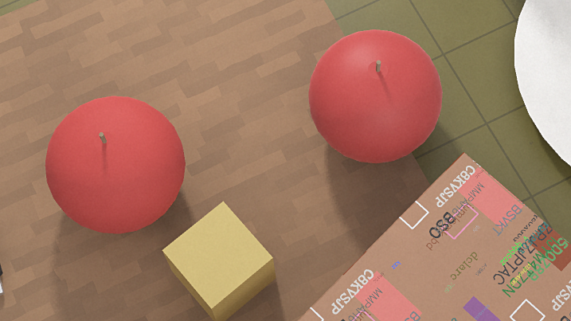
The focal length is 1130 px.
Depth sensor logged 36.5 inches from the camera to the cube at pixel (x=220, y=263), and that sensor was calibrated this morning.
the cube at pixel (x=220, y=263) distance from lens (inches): 36.5
